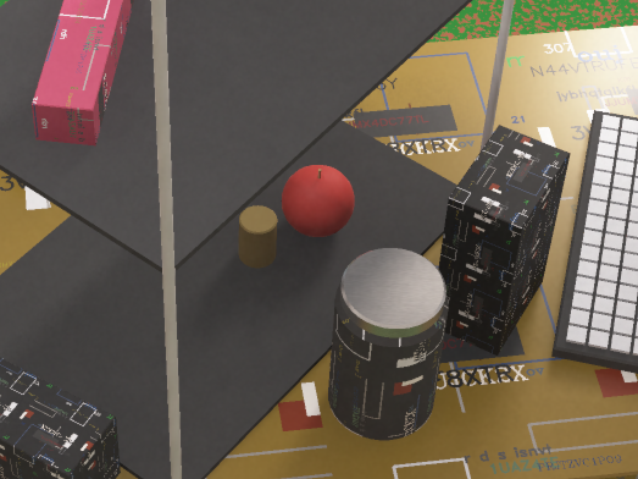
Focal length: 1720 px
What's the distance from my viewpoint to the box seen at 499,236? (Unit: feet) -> Roughly 4.5 ft
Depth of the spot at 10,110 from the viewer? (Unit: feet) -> Roughly 4.1 ft
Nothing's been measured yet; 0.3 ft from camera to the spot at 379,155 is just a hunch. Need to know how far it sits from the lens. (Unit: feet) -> Roughly 5.3 ft
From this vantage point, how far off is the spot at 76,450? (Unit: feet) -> Roughly 4.3 ft
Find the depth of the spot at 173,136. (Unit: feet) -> Roughly 4 ft
